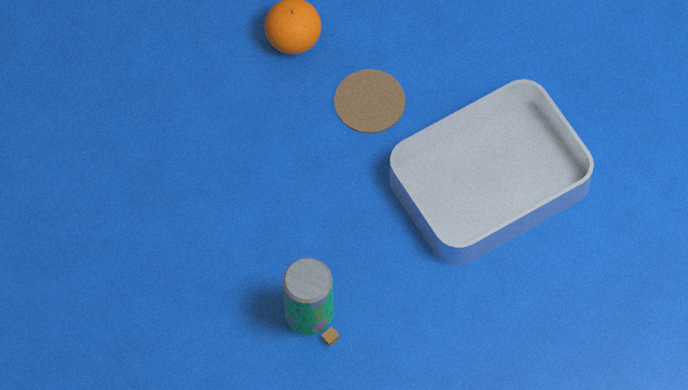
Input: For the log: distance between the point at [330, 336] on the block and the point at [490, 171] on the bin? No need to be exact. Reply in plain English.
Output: ~0.3 m
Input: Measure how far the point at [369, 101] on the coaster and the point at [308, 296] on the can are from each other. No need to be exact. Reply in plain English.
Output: Roughly 0.4 m in a straight line.
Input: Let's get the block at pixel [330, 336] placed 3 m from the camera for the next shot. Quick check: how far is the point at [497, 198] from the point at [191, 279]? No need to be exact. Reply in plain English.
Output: About 0.4 m, straight-line.
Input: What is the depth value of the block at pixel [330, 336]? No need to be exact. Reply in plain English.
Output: The camera is 2.9 m from the block at pixel [330, 336].
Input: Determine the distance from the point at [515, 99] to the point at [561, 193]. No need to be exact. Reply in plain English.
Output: About 0.2 m apart.
